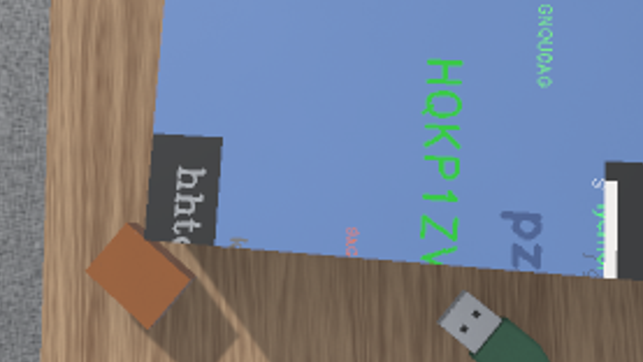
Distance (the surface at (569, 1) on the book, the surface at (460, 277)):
8 centimeters
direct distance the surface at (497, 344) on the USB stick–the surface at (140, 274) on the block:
10 centimeters
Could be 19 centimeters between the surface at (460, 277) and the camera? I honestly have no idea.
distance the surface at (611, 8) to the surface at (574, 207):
5 centimeters
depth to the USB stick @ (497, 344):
19 centimeters
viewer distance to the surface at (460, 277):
20 centimeters
